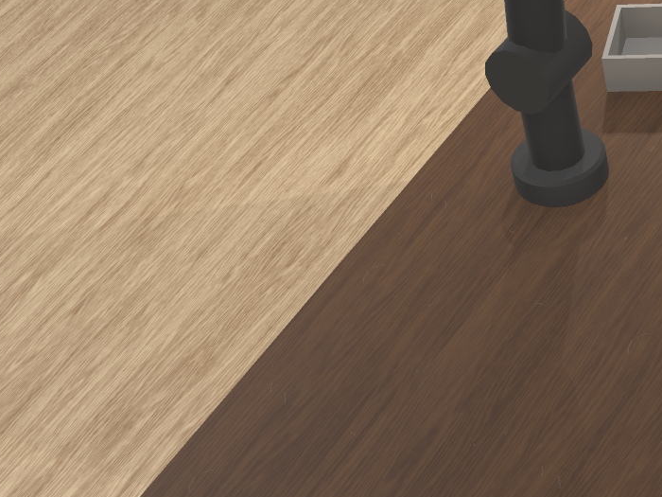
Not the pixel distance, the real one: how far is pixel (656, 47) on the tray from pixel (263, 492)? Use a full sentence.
From pixel (656, 47) on the tray to pixel (263, 492) it is 0.75 meters.

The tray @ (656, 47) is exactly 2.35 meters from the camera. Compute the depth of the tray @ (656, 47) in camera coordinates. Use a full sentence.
The tray @ (656, 47) sits 2.35 meters from the camera.

